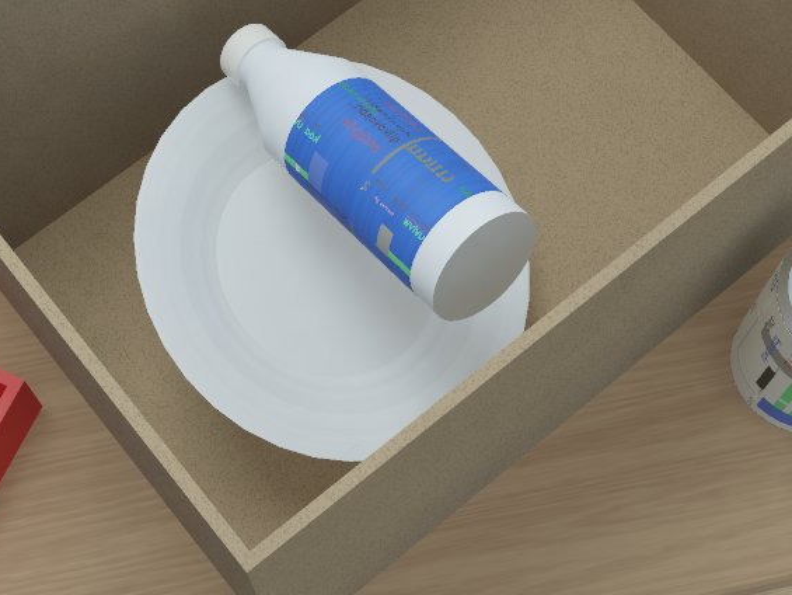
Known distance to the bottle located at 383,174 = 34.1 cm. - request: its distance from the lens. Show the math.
Depth ≈ 34.1 cm (given)
Answer: 34.1 cm
